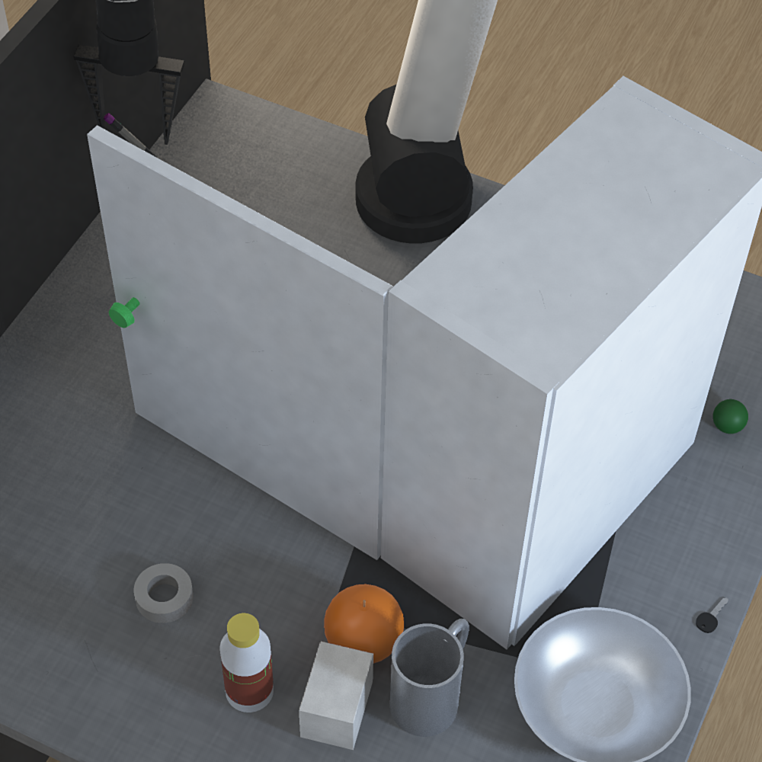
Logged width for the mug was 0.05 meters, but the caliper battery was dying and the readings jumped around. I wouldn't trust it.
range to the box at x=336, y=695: 1.61 meters
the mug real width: 0.07 meters
